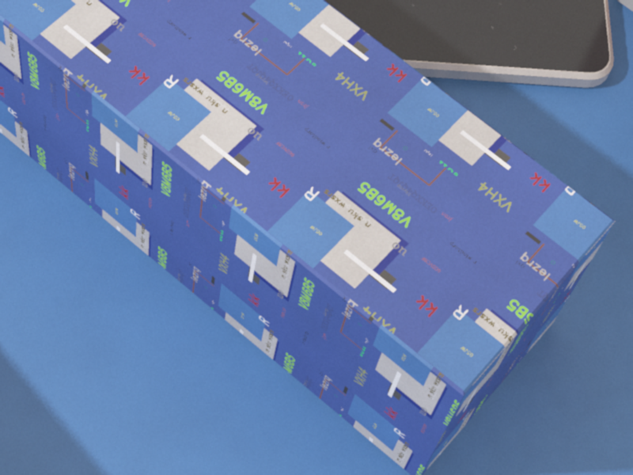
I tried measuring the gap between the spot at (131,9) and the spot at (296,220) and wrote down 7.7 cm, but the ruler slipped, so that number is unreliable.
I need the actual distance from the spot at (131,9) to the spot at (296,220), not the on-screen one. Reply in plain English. They're about 8.3 cm apart.
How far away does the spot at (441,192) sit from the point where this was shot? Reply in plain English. It's roughly 43.2 cm from the lens.
